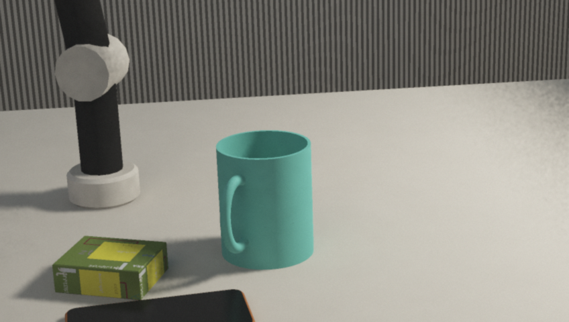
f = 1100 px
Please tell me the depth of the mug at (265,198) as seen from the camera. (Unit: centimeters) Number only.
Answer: 101.6
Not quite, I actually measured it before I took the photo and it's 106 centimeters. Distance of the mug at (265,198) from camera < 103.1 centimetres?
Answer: Nope
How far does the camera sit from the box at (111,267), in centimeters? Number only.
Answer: 102.8
